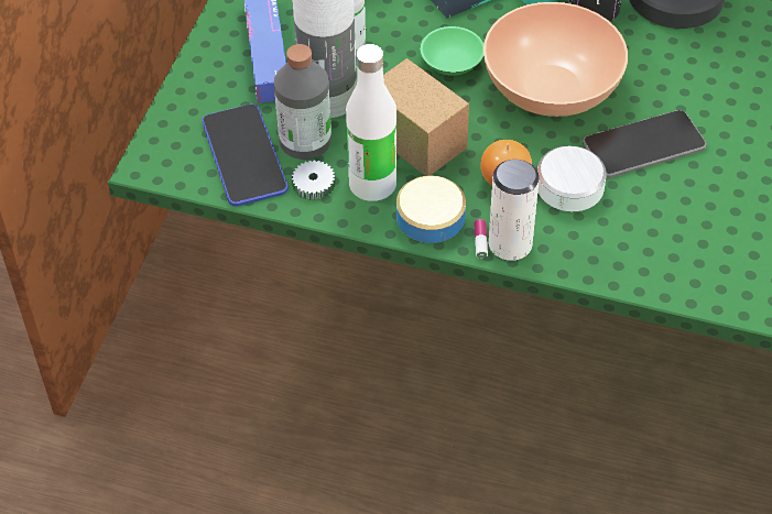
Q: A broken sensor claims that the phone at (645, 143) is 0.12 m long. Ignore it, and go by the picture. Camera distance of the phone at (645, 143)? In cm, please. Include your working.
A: True size ≈ 13.9 cm
Opposite edges: (598, 157), (696, 128)
Size in pixels = sqrt((696 - 598)^2 + (157 - 128)^2) = 102 px
Focal length ≈ 1510 px
Depth = focal length * true size / size in pixels = 1510 * 13.9 / 102 = 205.8 cm
